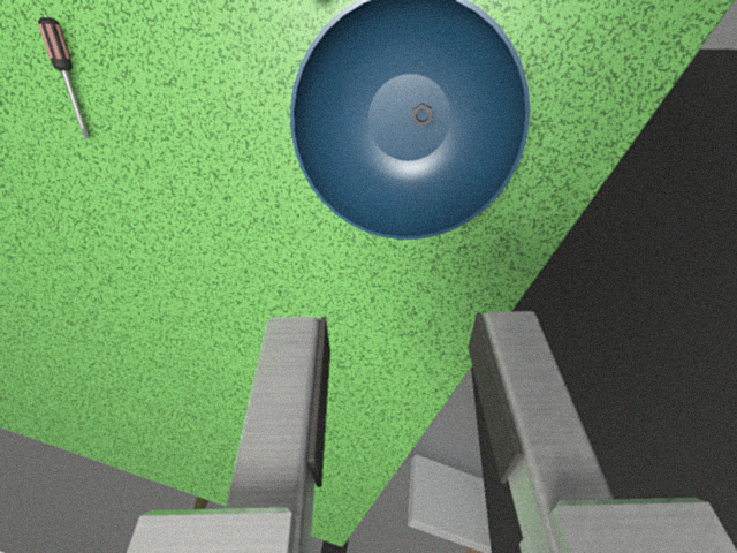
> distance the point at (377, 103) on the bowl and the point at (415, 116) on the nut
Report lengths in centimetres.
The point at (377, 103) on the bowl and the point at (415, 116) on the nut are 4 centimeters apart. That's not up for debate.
4 centimeters
